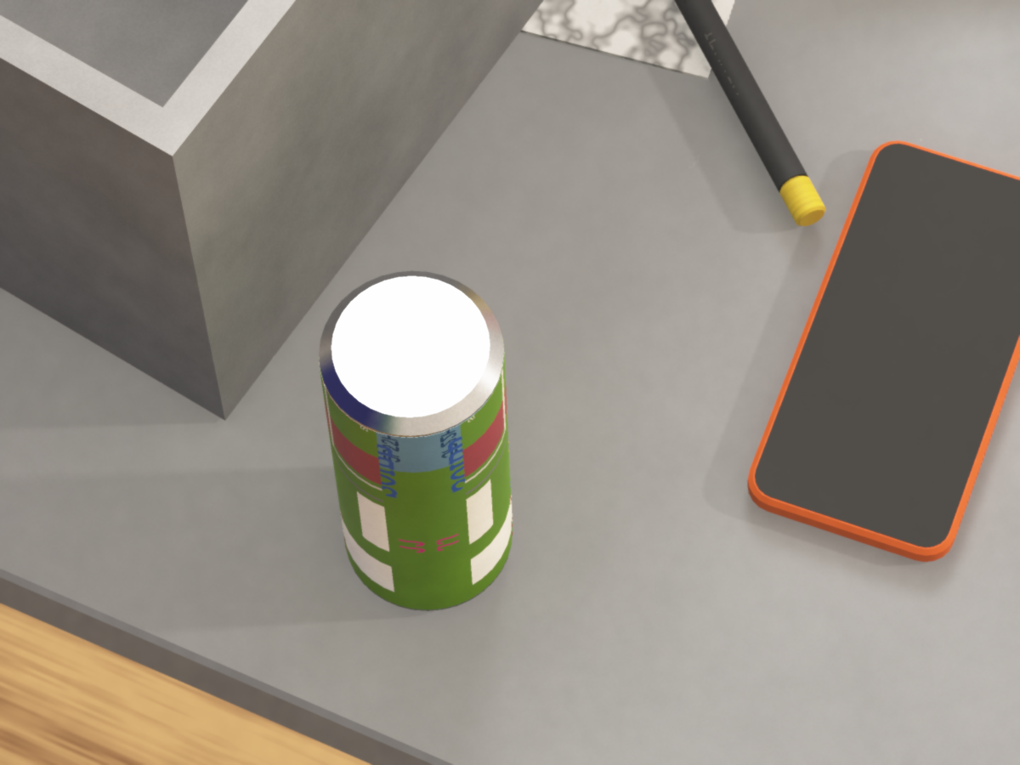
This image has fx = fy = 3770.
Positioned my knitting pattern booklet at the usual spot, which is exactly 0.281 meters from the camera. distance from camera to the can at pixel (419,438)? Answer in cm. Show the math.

Real span ≈ 5.1 cm
Opposite edges: (332, 448), (507, 432)
Span in the image = sqrt((507 - 332)^2 + (448 - 432)^2) = 176 px
Depth = focal length * real span / span in the image = 3770 * 5.1 / 176 = 109.2 cm
